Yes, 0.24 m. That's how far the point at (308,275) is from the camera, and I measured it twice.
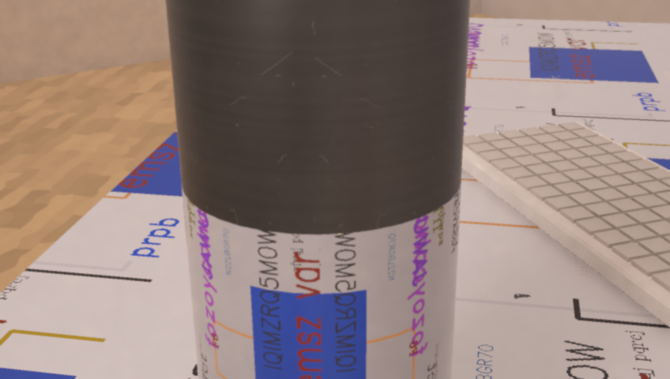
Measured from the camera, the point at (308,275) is 0.24 m away.
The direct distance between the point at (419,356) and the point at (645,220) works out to 0.344 m.
